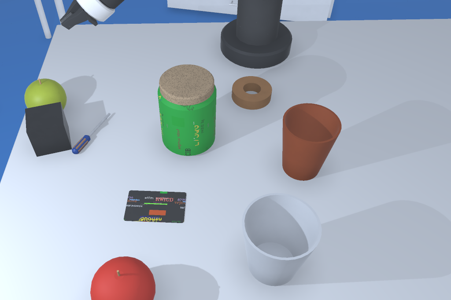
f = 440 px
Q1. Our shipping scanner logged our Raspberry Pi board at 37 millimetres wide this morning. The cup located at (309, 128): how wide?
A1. 73 millimetres

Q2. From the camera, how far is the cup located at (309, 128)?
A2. 667 millimetres

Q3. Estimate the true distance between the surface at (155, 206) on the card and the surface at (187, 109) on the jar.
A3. 149 millimetres

